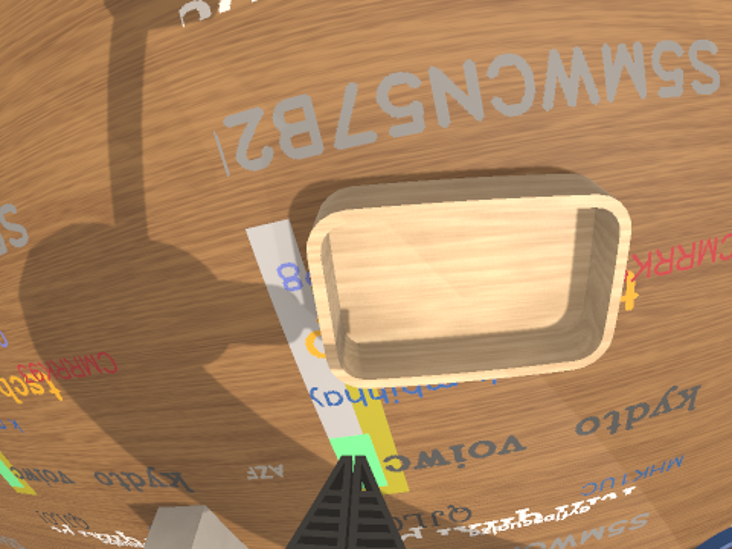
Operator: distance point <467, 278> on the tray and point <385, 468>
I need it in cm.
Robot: 13.6
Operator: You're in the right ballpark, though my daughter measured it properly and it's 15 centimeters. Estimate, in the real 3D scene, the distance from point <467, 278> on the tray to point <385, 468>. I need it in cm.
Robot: 15
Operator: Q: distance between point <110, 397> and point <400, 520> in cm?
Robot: 22.8
